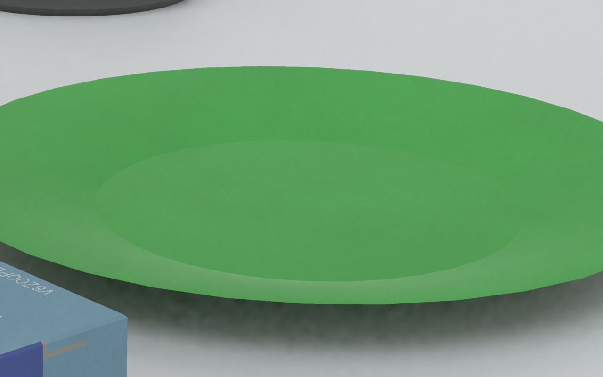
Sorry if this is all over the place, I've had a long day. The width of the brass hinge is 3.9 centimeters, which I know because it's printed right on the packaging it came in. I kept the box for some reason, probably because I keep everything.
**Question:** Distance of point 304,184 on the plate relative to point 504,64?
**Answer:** 19.8 centimeters

